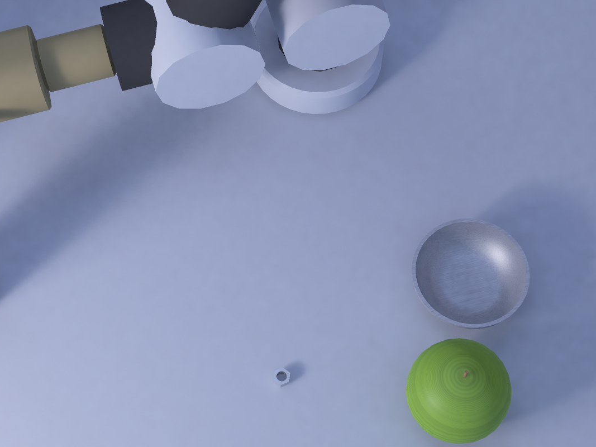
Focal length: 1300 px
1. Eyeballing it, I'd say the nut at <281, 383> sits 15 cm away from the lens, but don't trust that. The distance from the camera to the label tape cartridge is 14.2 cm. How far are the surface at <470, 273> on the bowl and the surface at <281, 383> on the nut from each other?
18.4 cm.
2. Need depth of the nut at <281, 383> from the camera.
103.4 cm.
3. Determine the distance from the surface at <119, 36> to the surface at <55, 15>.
19.1 cm.
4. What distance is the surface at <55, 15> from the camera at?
118.2 cm.
